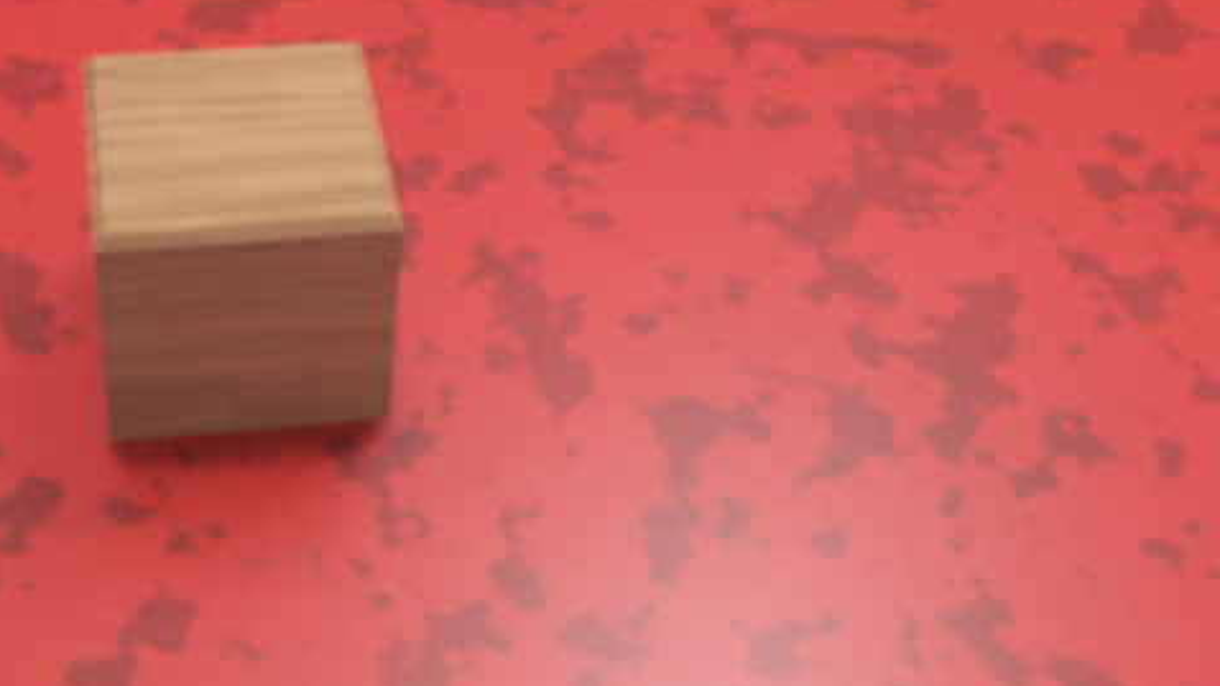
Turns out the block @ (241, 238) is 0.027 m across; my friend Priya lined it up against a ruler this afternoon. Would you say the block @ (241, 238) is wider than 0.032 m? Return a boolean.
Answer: False
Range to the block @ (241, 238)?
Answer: 0.165 m.
